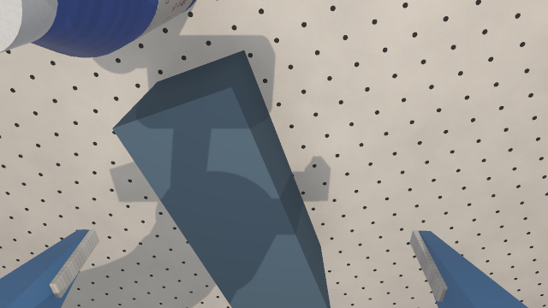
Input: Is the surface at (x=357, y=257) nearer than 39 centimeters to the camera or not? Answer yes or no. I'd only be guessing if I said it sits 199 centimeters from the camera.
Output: Yes
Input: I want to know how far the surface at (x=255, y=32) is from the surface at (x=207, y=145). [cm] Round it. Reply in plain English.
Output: The Euclidean distance from the surface at (x=255, y=32) to the surface at (x=207, y=145) measures 9 centimeters.
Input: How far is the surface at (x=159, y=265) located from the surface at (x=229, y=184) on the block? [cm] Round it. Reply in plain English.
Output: The Euclidean distance from the surface at (x=229, y=184) on the block to the surface at (x=159, y=265) measures 18 centimeters.
